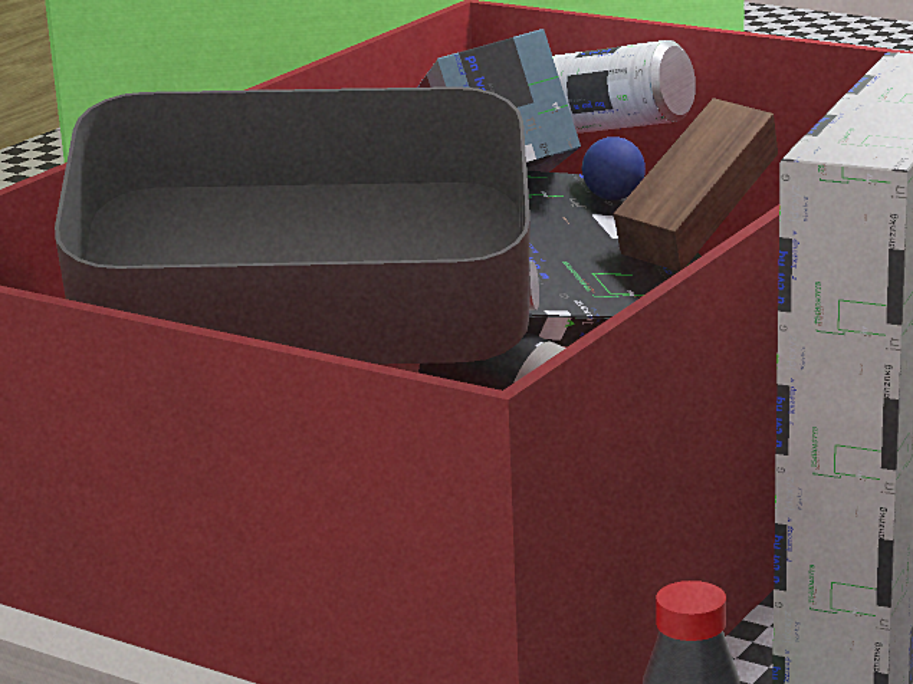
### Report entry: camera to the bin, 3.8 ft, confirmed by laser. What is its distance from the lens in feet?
3.8 ft.

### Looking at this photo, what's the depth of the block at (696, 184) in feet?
That's 4.1 ft.

